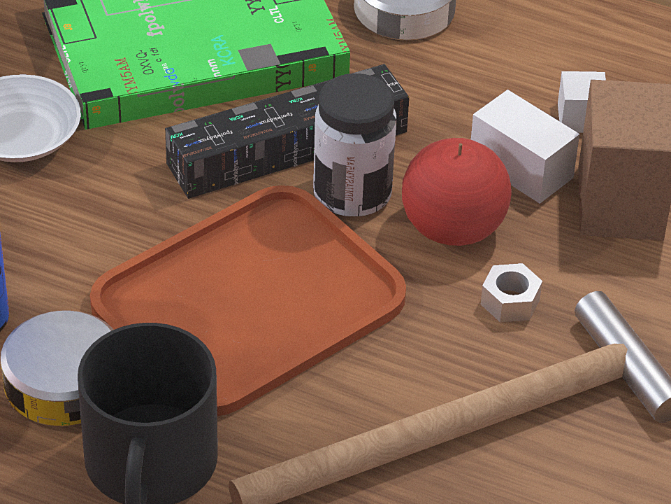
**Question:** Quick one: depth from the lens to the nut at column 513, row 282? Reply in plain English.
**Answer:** Approximately 1.66 meters.

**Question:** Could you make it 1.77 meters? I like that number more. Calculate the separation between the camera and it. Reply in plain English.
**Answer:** 1.66 meters from the camera.

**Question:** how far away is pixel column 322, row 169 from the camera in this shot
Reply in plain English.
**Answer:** Approximately 1.69 meters.

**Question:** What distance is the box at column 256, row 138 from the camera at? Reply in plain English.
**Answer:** About 1.72 meters from the camera.

